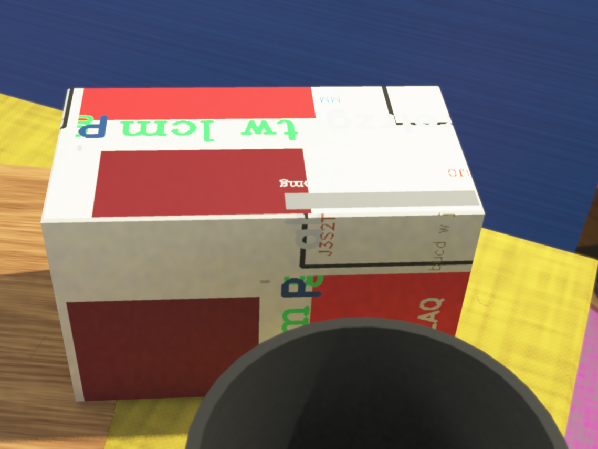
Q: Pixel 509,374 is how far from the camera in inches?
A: 7.8 inches.
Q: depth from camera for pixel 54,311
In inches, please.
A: 12.6 inches.
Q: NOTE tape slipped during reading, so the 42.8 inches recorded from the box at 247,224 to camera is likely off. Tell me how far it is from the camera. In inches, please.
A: 9.6 inches.
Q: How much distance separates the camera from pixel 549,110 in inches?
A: 25.8 inches.
